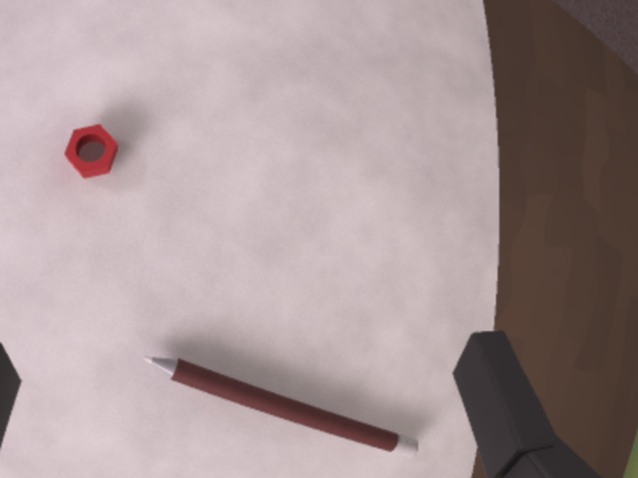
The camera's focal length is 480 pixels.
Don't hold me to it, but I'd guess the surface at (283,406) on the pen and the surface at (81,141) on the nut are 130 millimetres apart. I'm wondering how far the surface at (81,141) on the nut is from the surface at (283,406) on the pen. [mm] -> It comes to 139 millimetres.
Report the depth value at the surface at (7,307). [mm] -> 163 millimetres from the camera.
